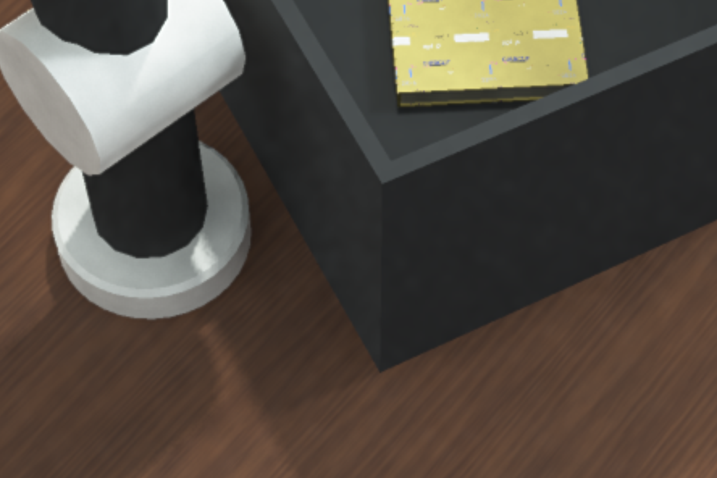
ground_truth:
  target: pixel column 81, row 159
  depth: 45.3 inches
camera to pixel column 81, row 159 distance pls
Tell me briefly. According to the information above, 45.3 inches.
